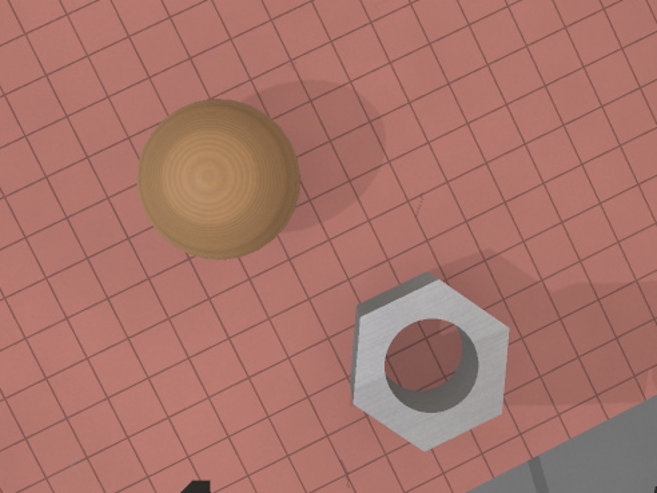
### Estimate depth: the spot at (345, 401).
19.5 cm

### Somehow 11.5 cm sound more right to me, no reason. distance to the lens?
19.5 cm

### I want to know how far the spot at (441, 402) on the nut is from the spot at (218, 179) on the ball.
8.4 cm

